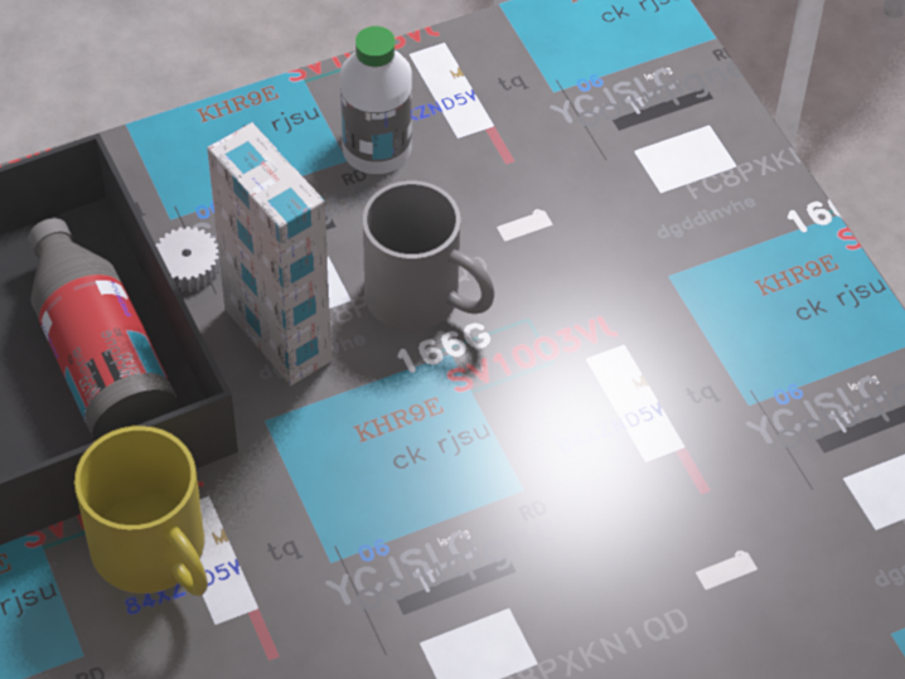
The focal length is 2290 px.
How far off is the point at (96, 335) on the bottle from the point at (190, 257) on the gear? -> Roughly 0.13 meters.
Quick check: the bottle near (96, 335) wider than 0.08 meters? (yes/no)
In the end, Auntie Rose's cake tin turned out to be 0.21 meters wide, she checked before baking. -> No.
